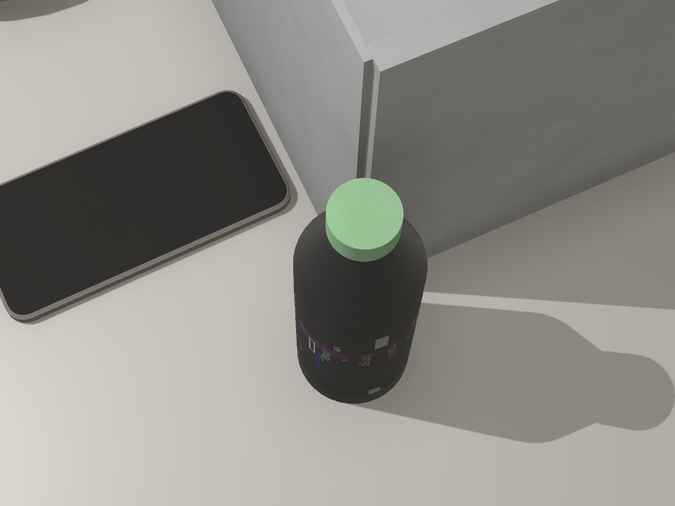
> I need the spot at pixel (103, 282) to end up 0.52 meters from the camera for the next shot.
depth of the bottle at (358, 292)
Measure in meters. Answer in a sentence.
In camera coordinates, the bottle at (358, 292) has a depth of 0.519 meters.
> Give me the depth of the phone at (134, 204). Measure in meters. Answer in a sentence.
The phone at (134, 204) sits 0.679 meters from the camera.
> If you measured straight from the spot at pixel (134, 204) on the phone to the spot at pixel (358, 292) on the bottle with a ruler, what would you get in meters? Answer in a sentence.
Measured in 3D, the distance from the spot at pixel (134, 204) on the phone to the spot at pixel (358, 292) on the bottle is 0.202 meters.
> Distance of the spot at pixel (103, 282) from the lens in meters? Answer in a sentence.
The depth of the spot at pixel (103, 282) is 0.663 meters.
